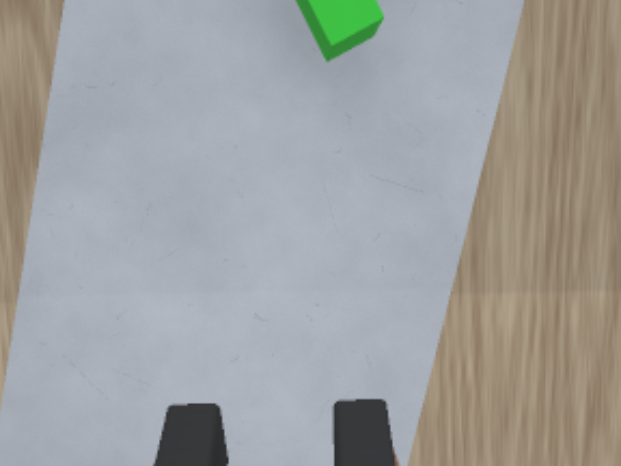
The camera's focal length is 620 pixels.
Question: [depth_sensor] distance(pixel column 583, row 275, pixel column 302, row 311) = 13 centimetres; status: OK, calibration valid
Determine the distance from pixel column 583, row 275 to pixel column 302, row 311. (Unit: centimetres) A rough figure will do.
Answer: 13 centimetres

